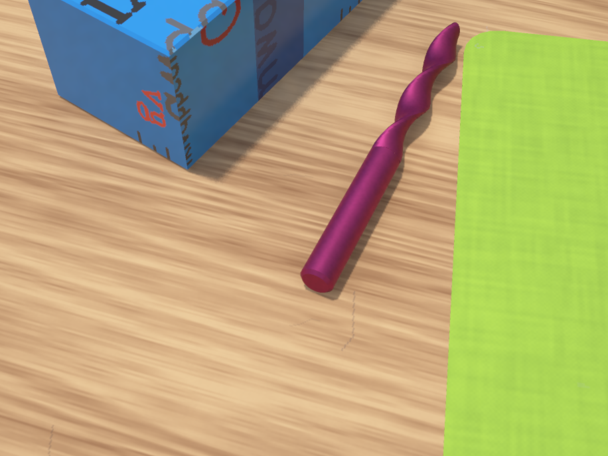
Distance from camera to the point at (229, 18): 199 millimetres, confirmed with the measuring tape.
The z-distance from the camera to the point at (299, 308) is 194 millimetres.
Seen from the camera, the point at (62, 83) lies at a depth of 227 millimetres.
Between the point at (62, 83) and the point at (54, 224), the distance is 43 millimetres.
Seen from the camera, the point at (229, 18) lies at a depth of 199 millimetres.
